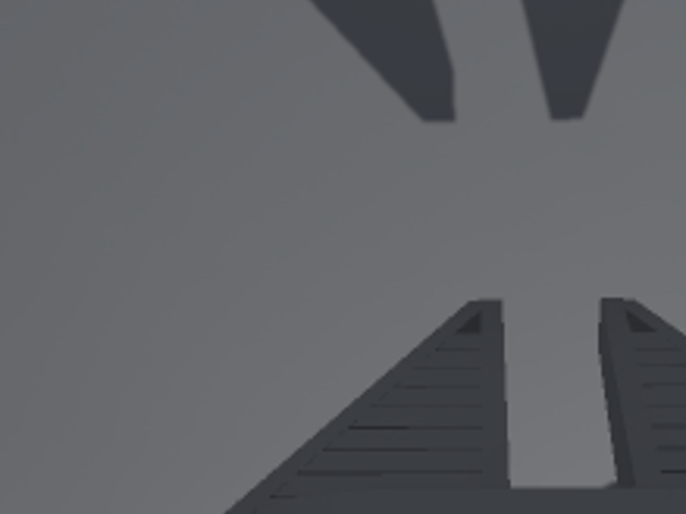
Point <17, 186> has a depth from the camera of 7 inches.
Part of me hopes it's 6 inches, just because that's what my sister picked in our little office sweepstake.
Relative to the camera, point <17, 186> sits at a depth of 7 inches.
